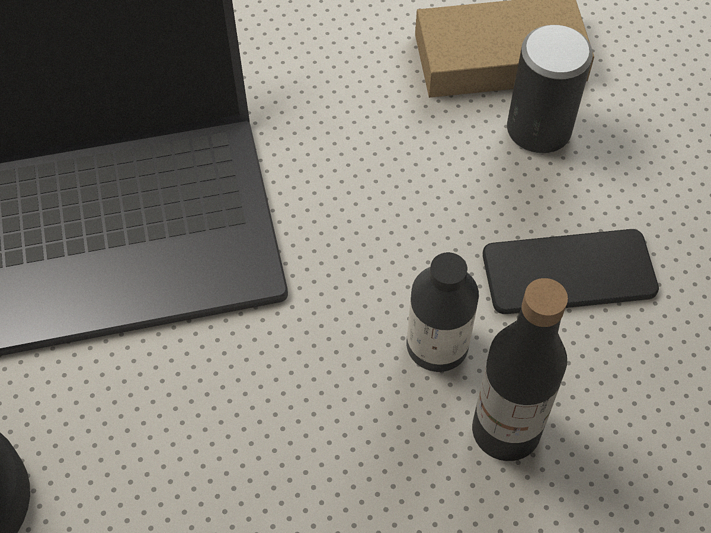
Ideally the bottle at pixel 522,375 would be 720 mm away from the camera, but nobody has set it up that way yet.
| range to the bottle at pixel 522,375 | 864 mm. |
